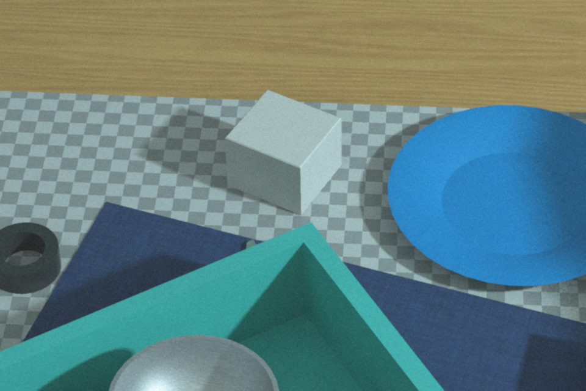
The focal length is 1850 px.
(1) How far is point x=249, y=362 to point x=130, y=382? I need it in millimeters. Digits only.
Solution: 74
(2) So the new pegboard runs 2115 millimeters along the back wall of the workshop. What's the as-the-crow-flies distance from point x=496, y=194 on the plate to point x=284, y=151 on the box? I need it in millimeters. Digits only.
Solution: 160
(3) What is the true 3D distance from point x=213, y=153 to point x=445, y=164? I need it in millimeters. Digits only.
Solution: 173
